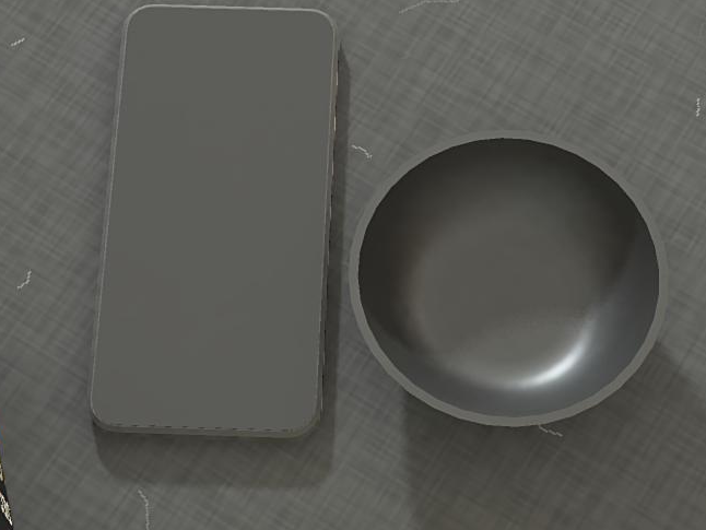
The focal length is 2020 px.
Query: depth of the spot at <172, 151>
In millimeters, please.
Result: About 682 mm.
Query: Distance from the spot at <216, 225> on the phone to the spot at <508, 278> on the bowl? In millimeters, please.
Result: About 98 mm.
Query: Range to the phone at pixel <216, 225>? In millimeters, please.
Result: About 672 mm.
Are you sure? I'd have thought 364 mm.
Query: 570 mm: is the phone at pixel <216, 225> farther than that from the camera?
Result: Yes.
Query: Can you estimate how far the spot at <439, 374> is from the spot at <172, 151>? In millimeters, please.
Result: About 120 mm.
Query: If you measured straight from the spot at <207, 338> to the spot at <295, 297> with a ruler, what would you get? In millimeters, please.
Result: About 32 mm.
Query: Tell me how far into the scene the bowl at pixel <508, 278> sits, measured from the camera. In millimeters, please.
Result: About 667 mm.
